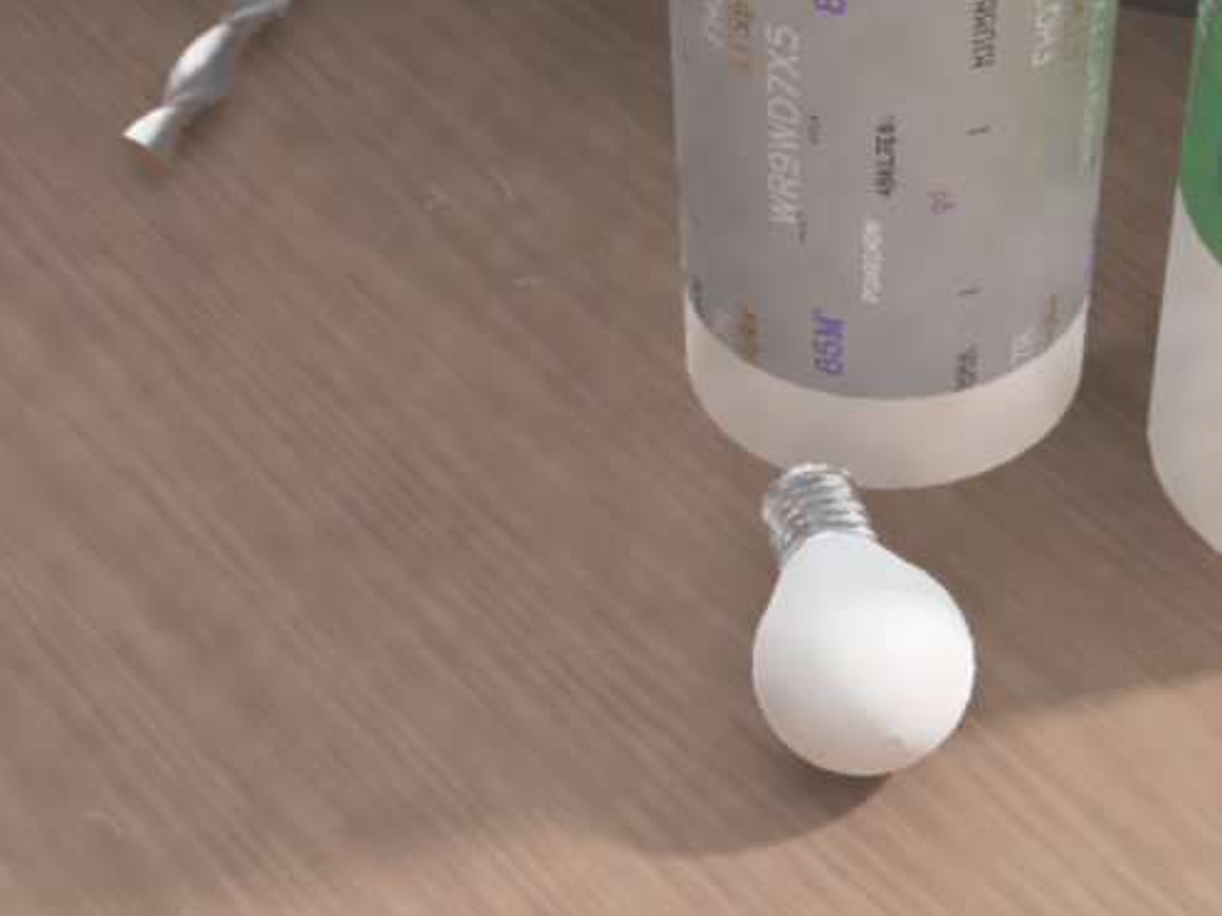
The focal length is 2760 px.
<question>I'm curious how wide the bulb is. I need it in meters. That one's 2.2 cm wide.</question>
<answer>0.022 m.</answer>
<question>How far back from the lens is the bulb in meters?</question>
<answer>0.295 m.</answer>
